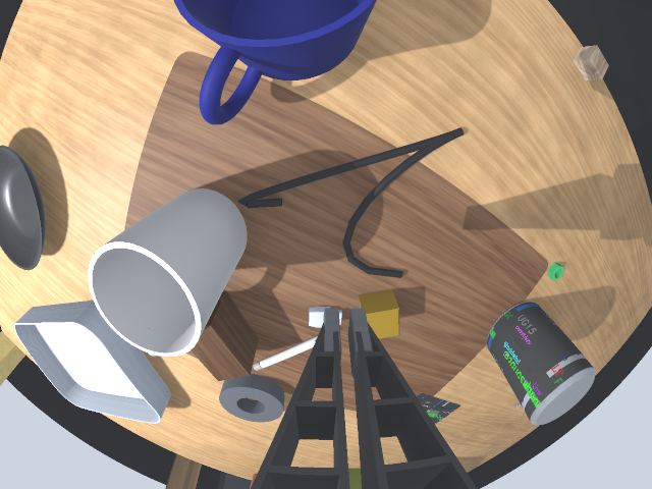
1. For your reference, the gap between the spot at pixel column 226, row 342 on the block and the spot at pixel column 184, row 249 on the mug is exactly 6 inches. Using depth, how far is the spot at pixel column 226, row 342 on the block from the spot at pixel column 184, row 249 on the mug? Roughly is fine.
6 inches.
